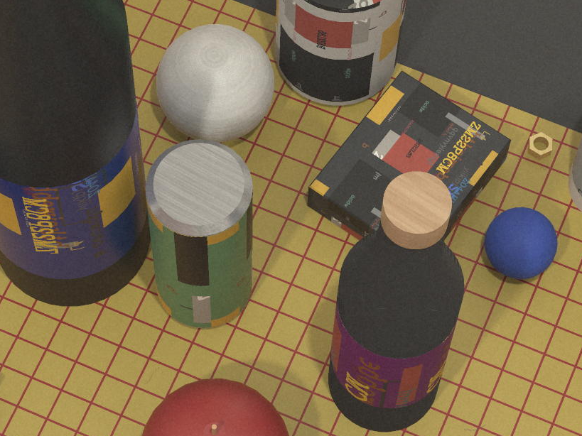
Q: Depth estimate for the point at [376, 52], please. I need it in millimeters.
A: approx. 1065 mm
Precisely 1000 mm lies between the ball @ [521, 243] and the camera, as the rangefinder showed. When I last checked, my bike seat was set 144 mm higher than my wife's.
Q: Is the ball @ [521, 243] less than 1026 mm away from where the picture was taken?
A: yes
